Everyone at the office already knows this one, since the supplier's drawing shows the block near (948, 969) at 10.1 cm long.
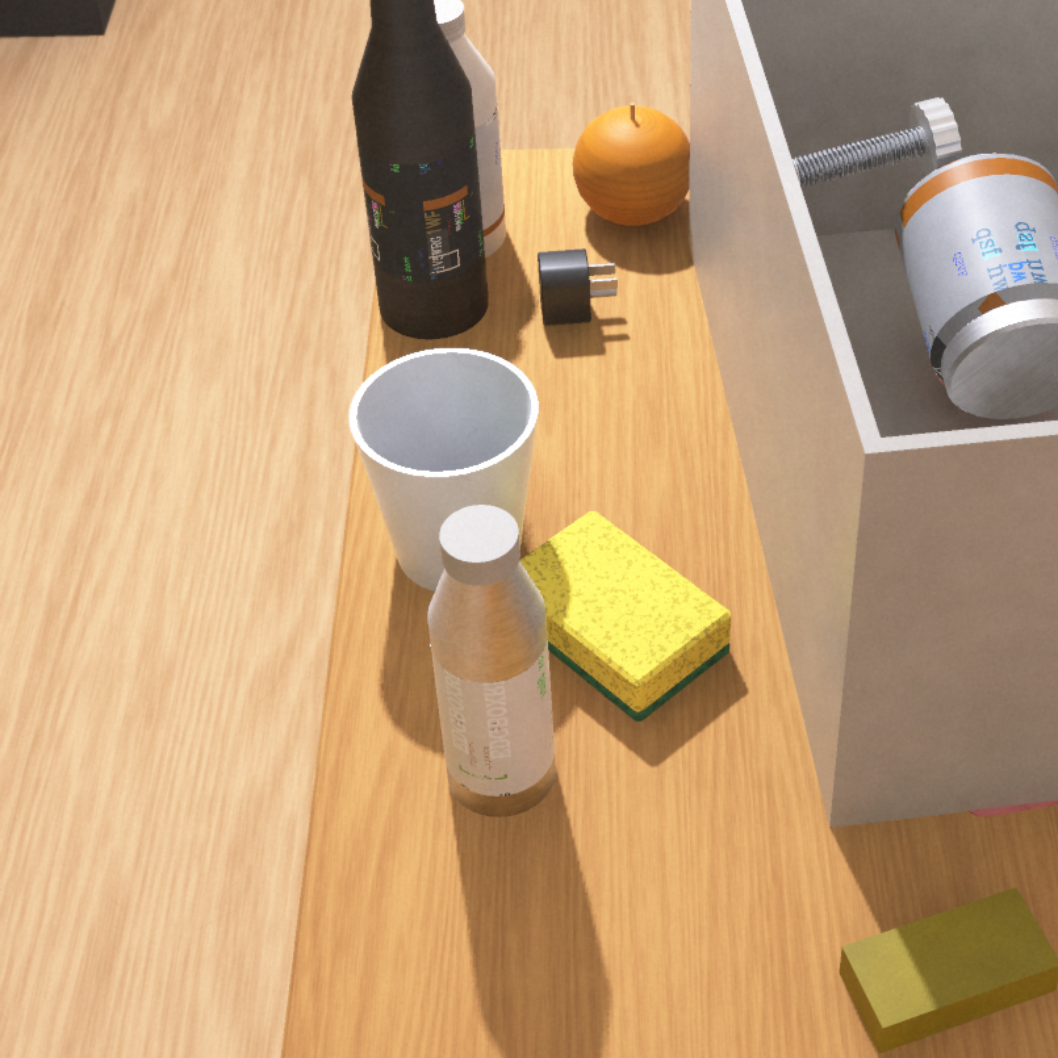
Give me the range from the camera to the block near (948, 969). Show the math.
Real size: about 10.1 cm (your figure)
Edges: (855, 1002), (1044, 934)
Size in pixels = sqrt((1044 - 855)^2 + (1002 - 934)^2) = 201 px
Focal length: about 1960 px
Distance from the camera = focal length * real size / size in pixels = 1960 * 10.1 / 201 = 98.5 cm
